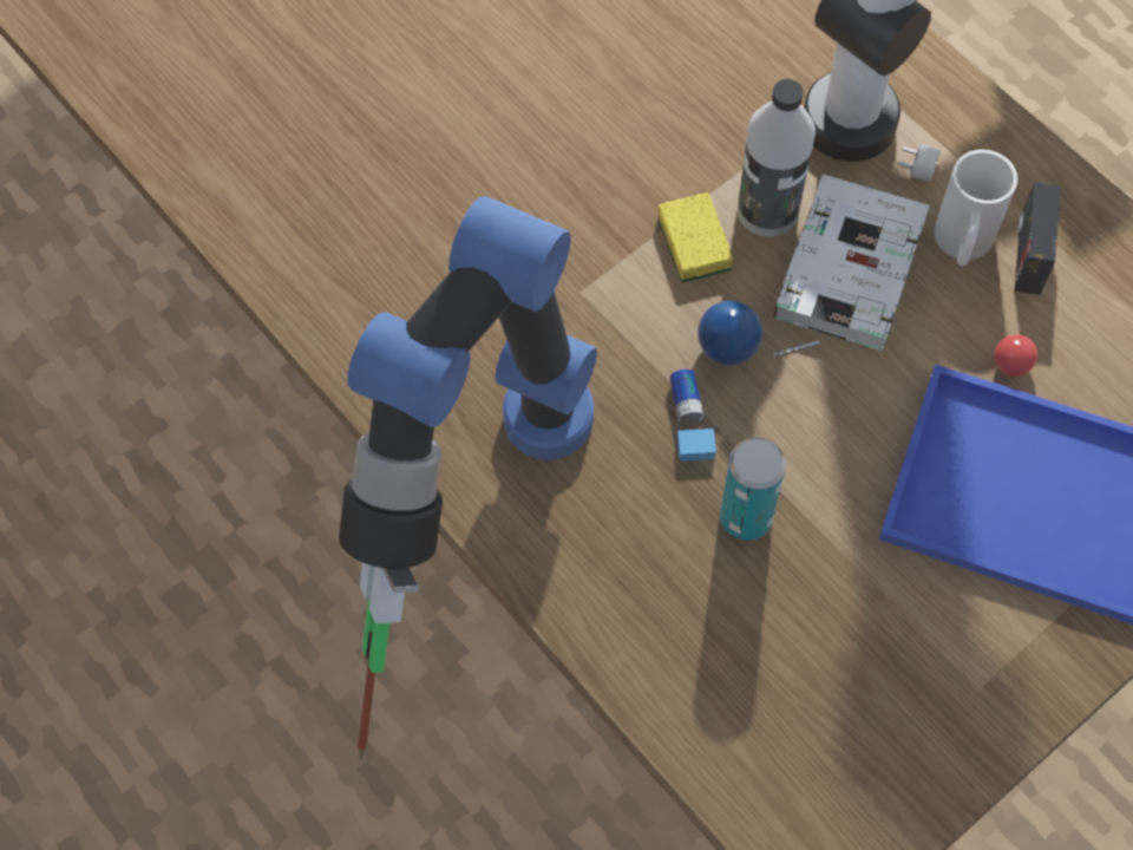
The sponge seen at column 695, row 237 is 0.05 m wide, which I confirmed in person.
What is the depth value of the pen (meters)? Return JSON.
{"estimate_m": 1.28}
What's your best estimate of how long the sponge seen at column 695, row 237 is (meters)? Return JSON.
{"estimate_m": 0.08}
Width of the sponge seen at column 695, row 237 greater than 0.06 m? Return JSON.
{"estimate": false}
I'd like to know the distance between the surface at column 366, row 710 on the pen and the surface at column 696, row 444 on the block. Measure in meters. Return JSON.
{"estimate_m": 0.36}
